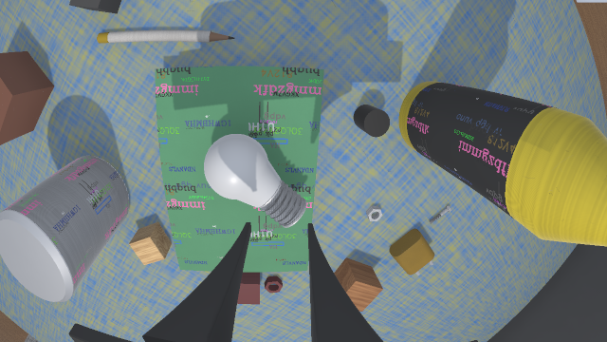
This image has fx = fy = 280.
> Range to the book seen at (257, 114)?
188 mm.
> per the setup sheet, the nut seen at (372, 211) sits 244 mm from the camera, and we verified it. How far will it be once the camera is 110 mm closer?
134 mm.
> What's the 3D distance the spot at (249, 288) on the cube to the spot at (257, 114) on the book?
153 mm.
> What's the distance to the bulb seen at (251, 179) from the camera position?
163 mm.
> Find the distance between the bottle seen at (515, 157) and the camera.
102 mm.
